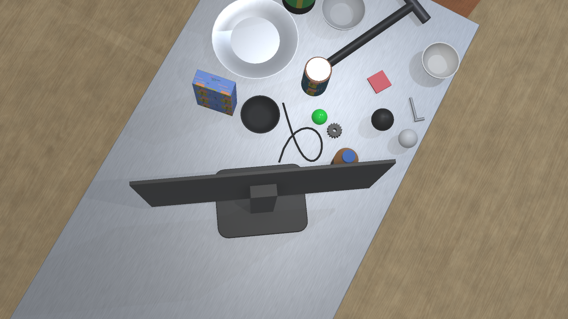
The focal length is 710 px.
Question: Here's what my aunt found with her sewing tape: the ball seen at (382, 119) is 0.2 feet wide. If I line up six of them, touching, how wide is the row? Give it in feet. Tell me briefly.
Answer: That comes to 1.2 feet.

